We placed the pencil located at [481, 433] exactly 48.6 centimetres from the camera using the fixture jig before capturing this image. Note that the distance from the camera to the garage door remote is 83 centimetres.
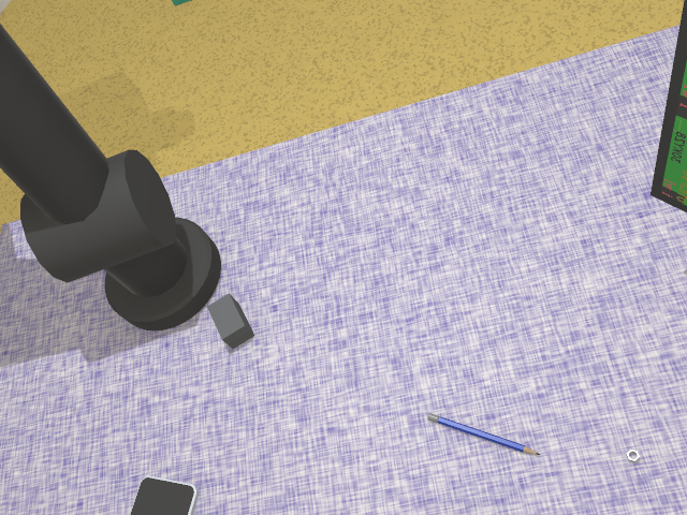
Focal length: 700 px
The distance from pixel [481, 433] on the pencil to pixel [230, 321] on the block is 21.8 centimetres.
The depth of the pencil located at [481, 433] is 48.6 centimetres.
